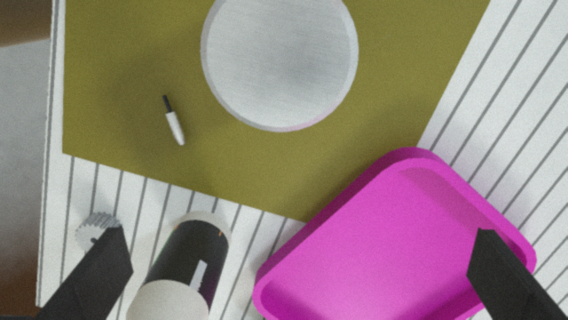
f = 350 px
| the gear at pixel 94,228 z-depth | 32.8 centimeters |
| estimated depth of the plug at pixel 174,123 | 28.8 centimeters |
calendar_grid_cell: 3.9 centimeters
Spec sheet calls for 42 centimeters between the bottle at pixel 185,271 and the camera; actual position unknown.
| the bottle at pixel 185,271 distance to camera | 26.6 centimeters |
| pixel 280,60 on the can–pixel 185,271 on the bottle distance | 18.1 centimeters |
